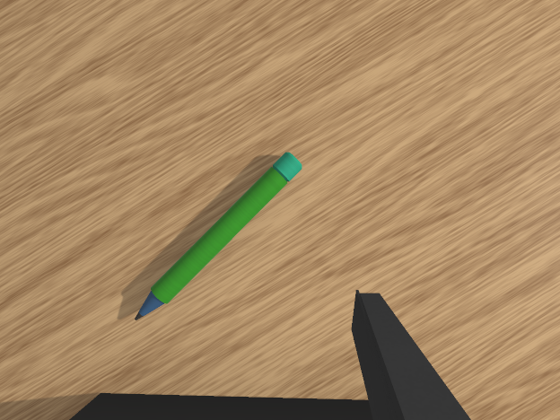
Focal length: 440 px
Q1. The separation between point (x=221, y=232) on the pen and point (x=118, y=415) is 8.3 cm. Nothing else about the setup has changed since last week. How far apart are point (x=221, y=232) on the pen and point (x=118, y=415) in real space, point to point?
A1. 8.3 cm

